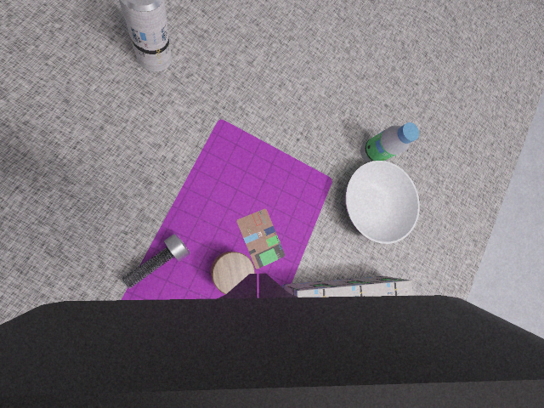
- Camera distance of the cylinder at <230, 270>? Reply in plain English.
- The depth is 40.7 centimeters.
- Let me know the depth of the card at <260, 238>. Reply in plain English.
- Close to 47.4 centimeters.
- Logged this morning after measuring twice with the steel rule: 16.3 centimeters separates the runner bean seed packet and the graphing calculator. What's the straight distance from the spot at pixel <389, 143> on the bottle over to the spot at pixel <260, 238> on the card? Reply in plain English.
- It's about 26.2 centimeters.
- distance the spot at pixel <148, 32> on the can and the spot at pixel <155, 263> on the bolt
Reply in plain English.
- 30.9 centimeters or so.
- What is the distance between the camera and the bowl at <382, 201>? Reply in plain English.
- 54.1 centimeters.
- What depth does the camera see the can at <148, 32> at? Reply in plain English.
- The depth is 38.1 centimeters.
